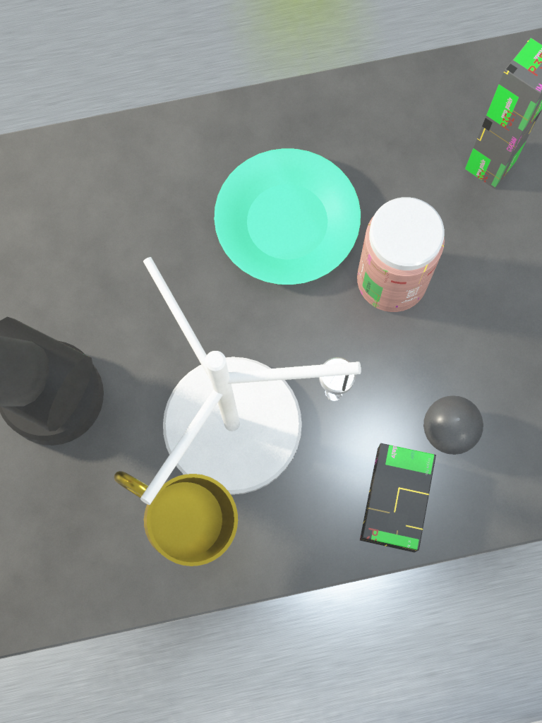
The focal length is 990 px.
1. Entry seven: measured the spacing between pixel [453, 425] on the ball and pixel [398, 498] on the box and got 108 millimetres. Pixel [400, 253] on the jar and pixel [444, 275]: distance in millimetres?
about 190 millimetres
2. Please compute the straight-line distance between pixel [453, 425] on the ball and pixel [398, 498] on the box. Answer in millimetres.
108 millimetres
